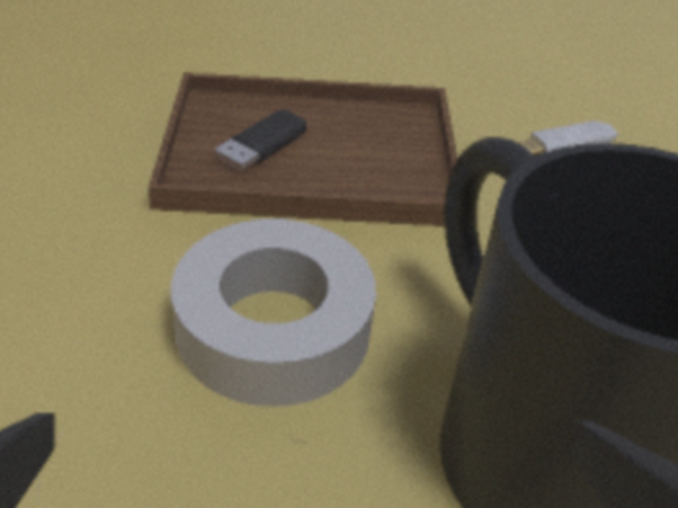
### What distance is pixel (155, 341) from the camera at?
9.4 inches

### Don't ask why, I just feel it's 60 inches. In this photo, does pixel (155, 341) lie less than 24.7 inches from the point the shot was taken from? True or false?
True

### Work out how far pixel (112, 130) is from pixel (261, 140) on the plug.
2.6 inches

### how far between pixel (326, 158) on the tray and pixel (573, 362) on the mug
6.9 inches

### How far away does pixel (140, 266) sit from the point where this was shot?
10.4 inches

